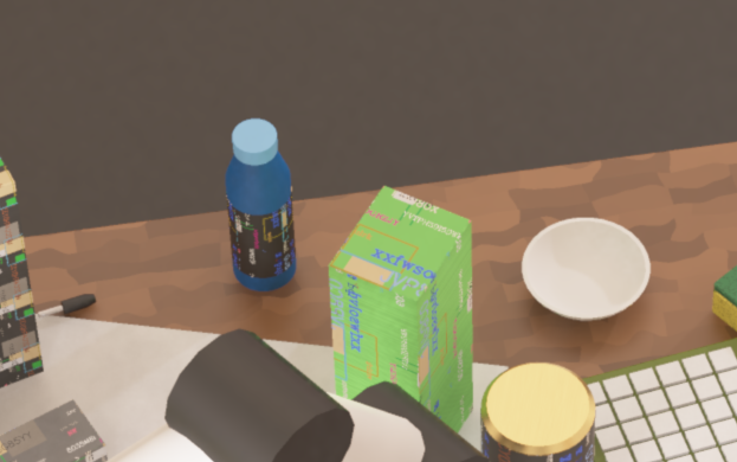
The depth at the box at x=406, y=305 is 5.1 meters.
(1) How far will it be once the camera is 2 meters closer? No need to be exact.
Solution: 3.1 meters.
